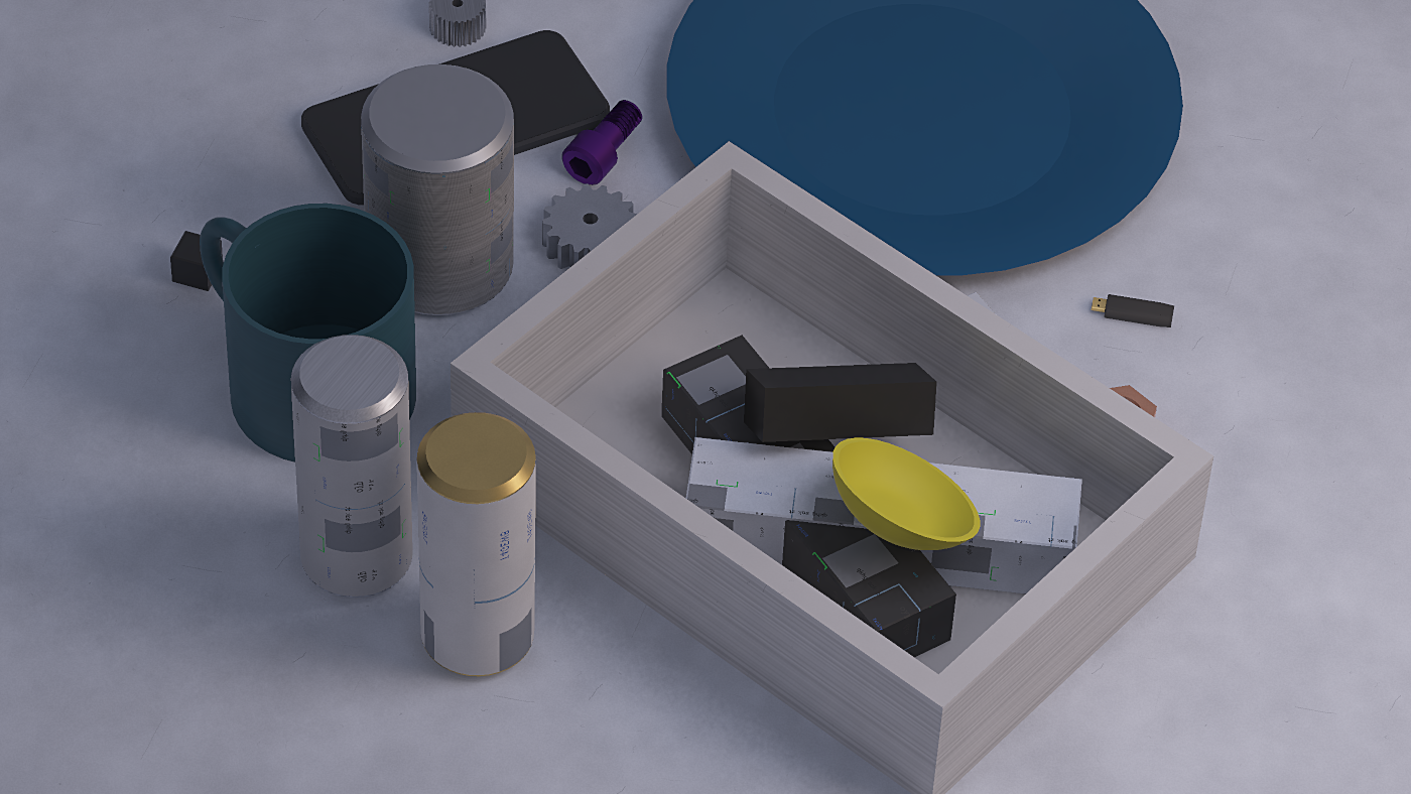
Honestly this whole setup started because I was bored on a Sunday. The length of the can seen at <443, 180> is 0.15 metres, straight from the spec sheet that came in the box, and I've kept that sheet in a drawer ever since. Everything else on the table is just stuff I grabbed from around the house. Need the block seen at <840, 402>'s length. roughly 0.11 metres
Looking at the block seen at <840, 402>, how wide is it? roughly 0.04 metres
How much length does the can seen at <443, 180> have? 0.15 metres
